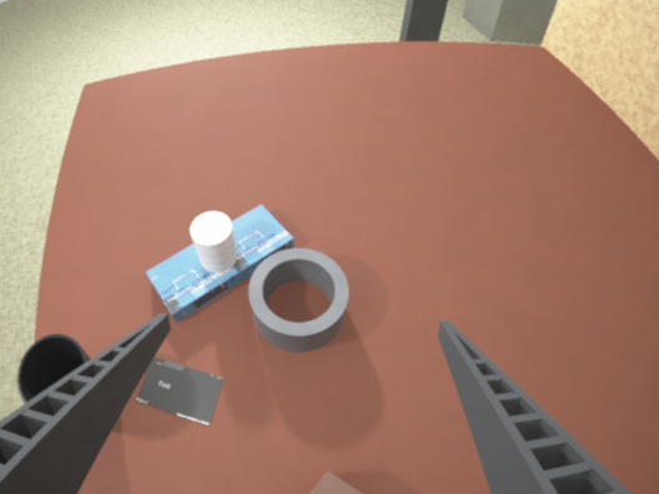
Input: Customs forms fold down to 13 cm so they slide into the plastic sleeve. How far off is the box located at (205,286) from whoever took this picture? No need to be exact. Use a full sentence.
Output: Along the camera's viewing axis, the box located at (205,286) is 44 cm out.
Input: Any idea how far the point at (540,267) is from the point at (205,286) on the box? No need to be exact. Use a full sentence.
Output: The segment joining the point at (205,286) on the box and the point at (540,267) has a length of 44 cm.
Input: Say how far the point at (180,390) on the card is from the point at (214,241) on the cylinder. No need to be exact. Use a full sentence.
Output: The Euclidean distance from the point at (180,390) on the card to the point at (214,241) on the cylinder measures 16 cm.
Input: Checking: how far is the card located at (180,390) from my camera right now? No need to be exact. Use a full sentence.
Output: The z-distance from the camera to the card located at (180,390) is 39 cm.
